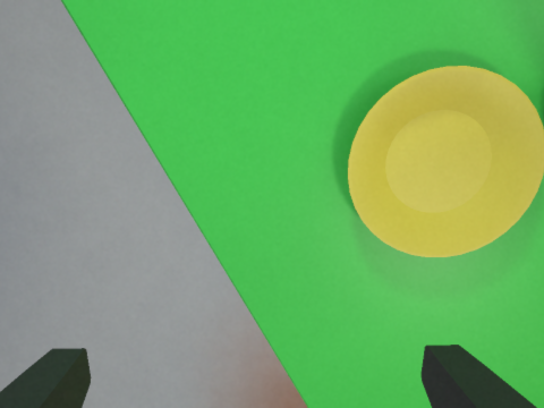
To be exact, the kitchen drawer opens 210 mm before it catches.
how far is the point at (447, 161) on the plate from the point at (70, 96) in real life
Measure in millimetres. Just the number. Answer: 846
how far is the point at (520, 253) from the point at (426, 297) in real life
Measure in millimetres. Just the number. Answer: 86
